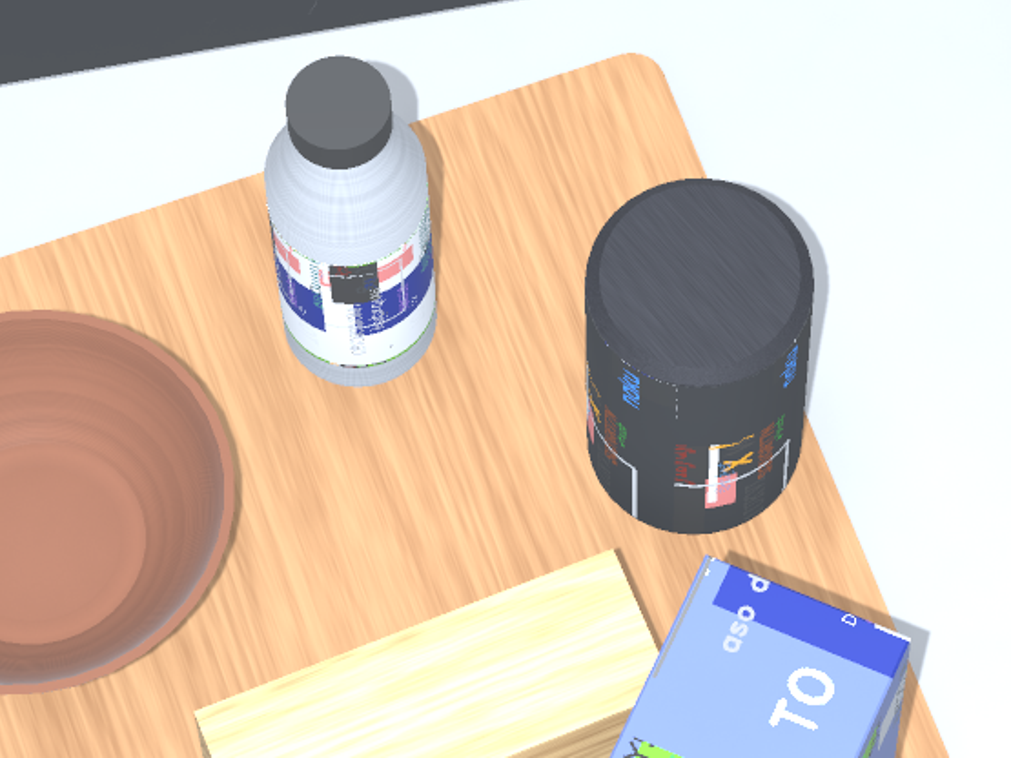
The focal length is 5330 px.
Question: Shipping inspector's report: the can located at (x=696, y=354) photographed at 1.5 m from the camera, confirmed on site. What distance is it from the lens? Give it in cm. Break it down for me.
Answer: Distance = 150.0 cm, as given
So the depth is 150.0 cm.
